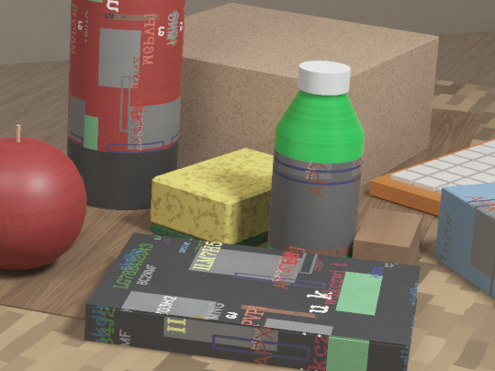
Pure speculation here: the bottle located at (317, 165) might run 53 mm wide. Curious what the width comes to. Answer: 51 mm
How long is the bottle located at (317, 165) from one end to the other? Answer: 113 mm
